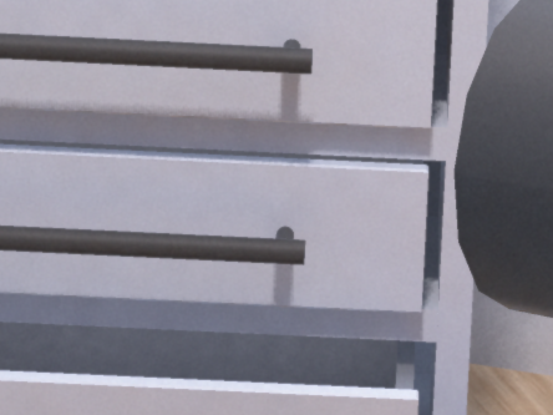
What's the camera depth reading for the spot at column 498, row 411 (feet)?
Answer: around 4.9 ft
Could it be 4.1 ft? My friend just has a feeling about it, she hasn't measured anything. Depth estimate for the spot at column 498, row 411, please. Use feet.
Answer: around 4.9 ft
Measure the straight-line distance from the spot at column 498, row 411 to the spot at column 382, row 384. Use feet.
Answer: around 0.3 ft
